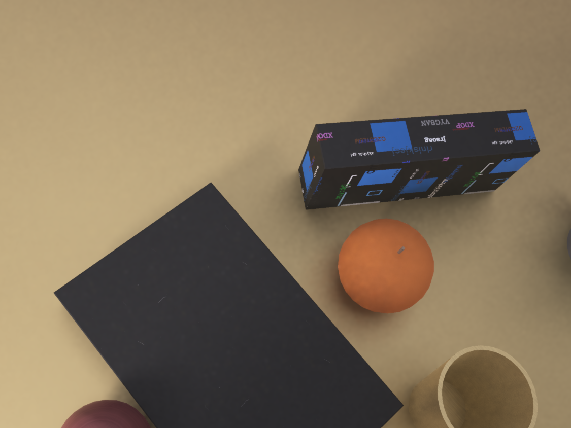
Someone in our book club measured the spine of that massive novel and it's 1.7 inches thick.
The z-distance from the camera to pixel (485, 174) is 21 inches.
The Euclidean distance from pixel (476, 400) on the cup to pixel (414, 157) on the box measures 7.7 inches.
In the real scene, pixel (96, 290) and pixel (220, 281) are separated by 3.6 inches, point to point.
